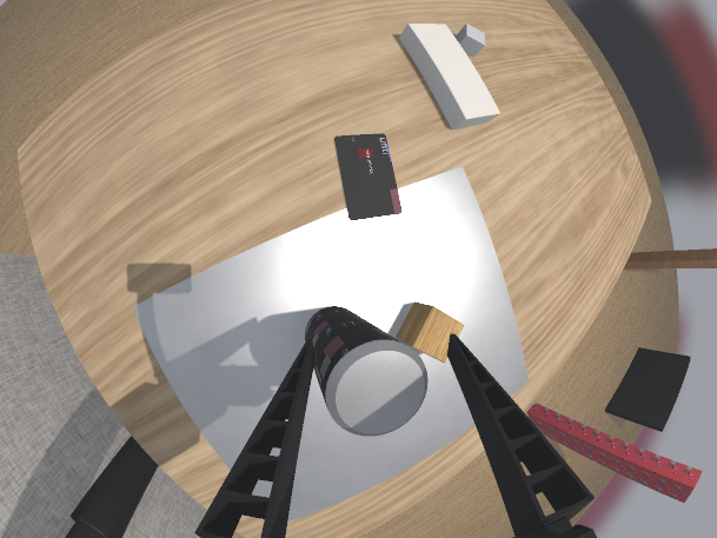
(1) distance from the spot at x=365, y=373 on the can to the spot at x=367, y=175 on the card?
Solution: 195 mm
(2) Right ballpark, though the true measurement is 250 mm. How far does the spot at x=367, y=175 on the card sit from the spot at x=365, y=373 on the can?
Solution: 250 mm
